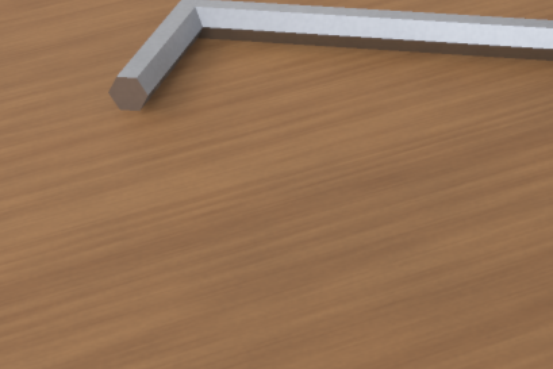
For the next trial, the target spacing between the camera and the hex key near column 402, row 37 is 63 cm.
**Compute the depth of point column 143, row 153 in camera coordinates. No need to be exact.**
33 cm

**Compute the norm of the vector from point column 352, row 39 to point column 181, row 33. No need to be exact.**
3 cm

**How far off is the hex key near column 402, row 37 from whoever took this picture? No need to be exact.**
35 cm

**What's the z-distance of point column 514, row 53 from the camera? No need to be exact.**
35 cm

